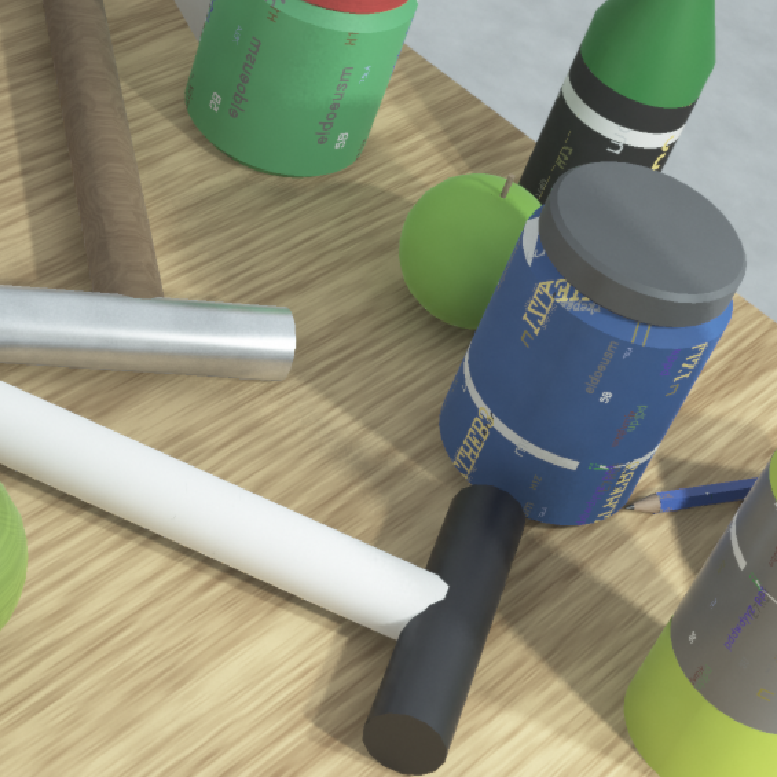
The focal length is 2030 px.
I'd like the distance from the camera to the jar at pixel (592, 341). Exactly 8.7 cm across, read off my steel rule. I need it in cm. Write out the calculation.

Actual size ≈ 8.7 cm (given)
Endpoints: (495, 288), (687, 396)
Size in the image = √((687 - 495)² + (396 - 288)²) = 220 px
Distance from the camera = focal length · actual size / size in the image = 2030 · 8.7 / 220 = 80.3 cm
